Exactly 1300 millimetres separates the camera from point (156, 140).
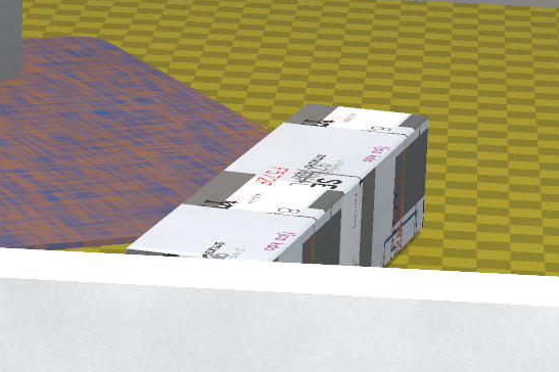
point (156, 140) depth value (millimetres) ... 1300
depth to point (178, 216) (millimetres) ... 1058
